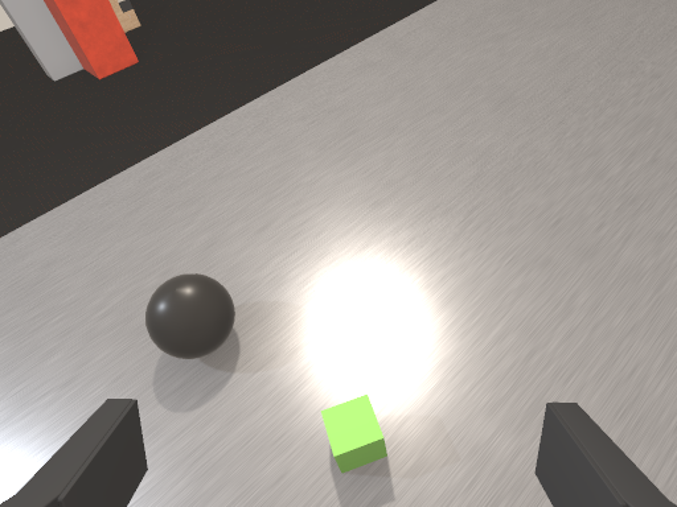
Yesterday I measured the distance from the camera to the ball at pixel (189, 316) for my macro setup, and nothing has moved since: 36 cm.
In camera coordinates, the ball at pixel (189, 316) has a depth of 36 cm.
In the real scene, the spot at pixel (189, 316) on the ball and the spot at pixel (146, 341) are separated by 11 cm, point to point.
